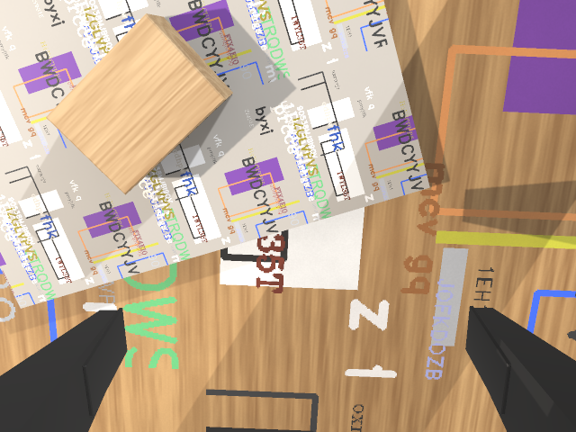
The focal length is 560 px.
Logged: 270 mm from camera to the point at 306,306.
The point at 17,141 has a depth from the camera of 235 mm.
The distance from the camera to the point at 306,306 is 270 mm.
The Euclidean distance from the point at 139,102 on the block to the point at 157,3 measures 46 mm.
